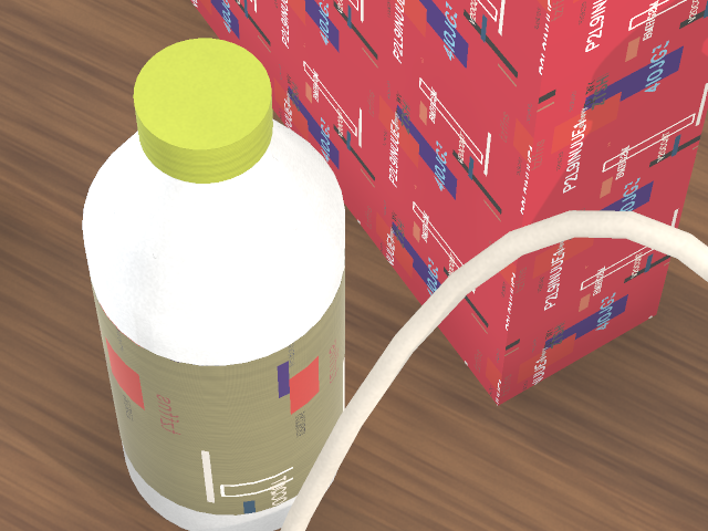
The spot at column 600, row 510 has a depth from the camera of 23.5in.
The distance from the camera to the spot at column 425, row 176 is 22.6in.
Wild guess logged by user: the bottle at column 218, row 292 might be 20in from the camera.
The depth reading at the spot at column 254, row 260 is 19.2in.
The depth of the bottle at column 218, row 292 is 19.2in.
